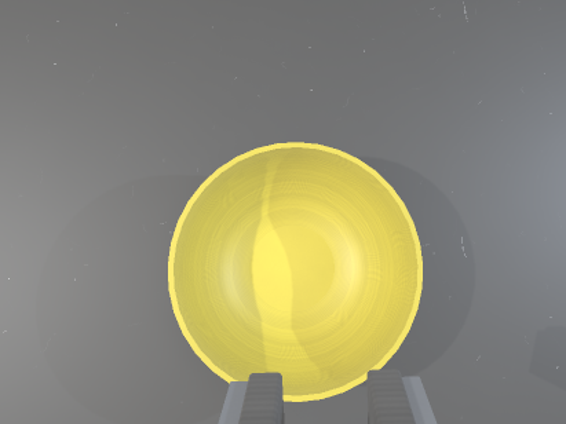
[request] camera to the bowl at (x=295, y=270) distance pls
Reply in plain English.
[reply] The camera is separated from the bowl at (x=295, y=270) by 32.5 cm.
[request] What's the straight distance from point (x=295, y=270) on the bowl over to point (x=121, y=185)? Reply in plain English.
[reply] The segment joining point (x=295, y=270) on the bowl and point (x=121, y=185) has a length of 12.7 cm.
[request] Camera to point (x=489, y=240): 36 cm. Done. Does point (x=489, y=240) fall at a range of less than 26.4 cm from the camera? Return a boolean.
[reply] False
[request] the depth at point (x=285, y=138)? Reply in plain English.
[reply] The distance between the lens and point (x=285, y=138) is 36.4 cm.
